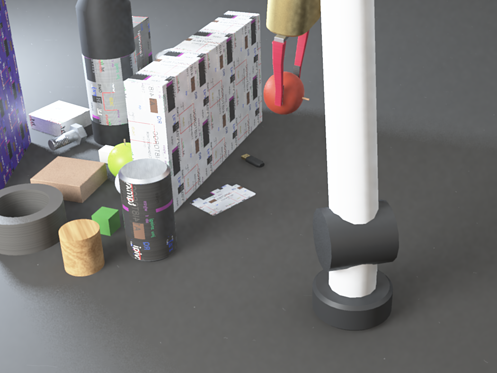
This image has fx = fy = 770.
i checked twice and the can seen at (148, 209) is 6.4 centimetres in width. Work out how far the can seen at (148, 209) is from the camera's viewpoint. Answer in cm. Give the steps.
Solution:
Physical span ≈ 6.4 cm, as given
Edge pixels: (122, 212), (173, 207)
Span in pixels = √((173 − 122)² + (212 − 207)²) = 51 px
Distance from the camera = focal length × physical span / span in pixels = 770 × 6.4 / 51 = 96.6 cm
